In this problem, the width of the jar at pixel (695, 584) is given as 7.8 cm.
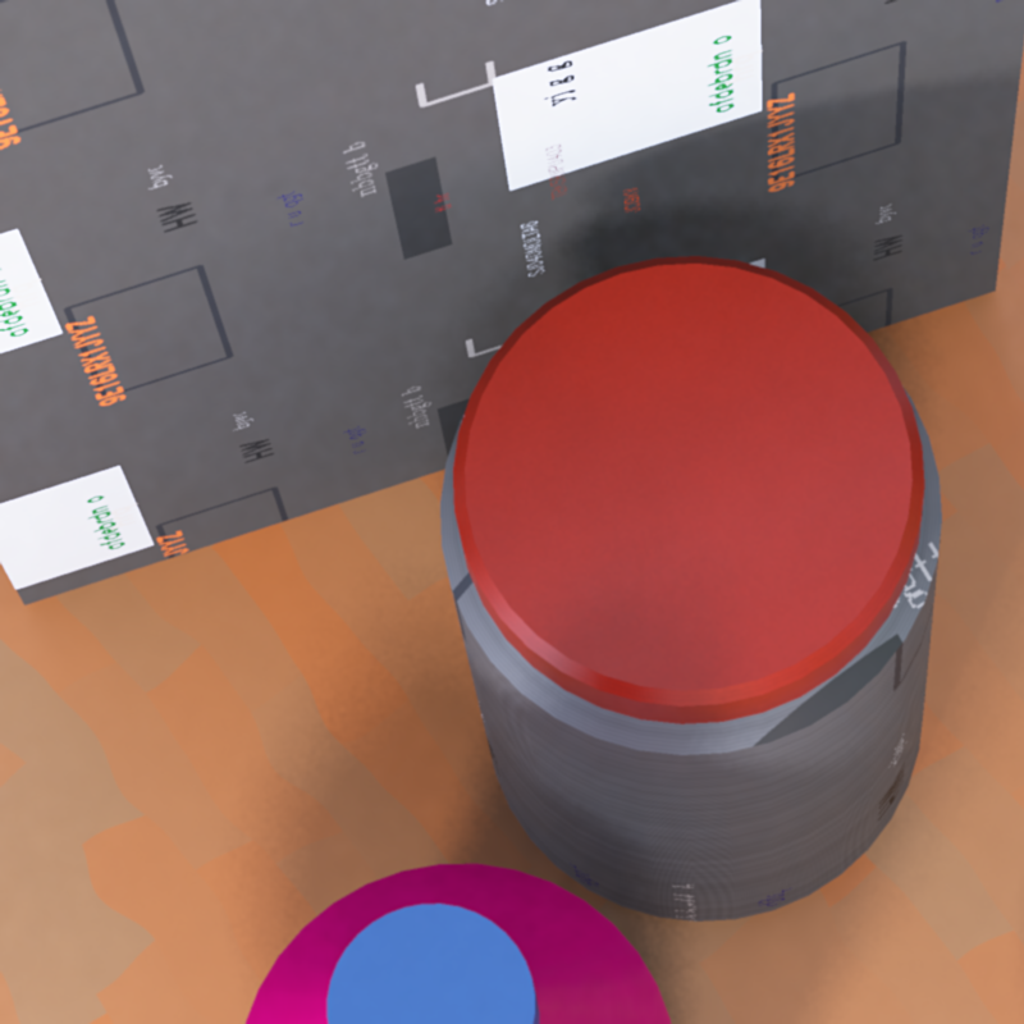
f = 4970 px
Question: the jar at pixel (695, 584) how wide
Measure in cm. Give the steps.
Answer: Physical span: about 7.8 cm (as stated)
No estimate is needed, so the answer is 7.8 cm.
